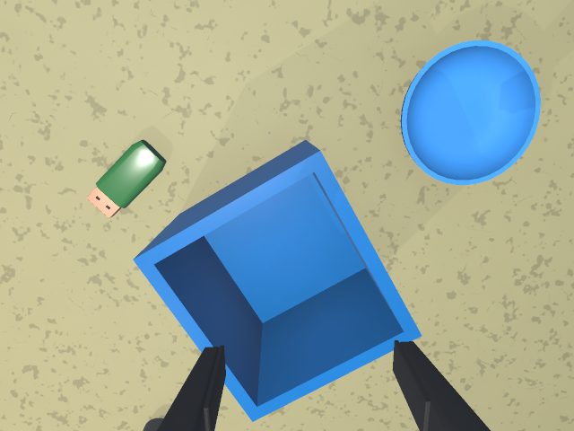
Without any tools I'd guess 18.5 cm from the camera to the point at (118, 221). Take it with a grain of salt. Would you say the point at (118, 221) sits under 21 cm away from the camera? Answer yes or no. no
